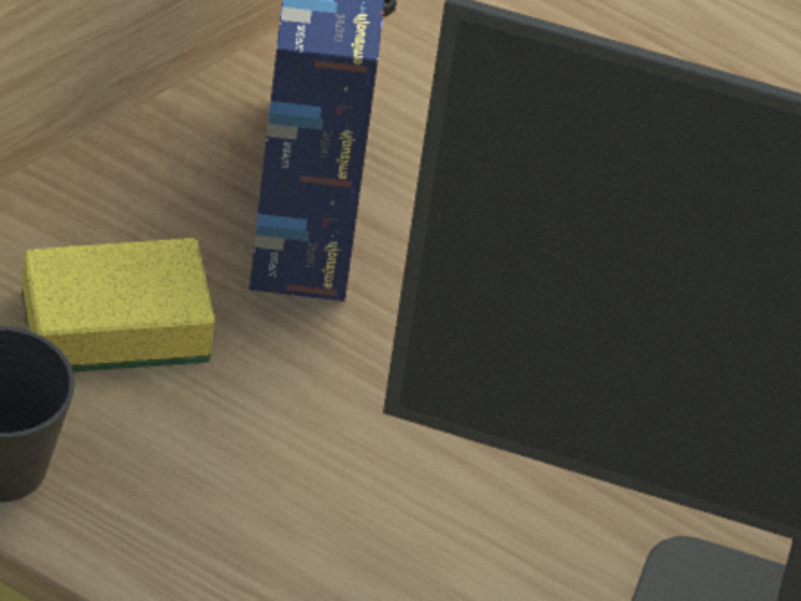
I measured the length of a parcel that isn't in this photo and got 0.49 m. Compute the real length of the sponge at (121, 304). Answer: approximately 0.11 m
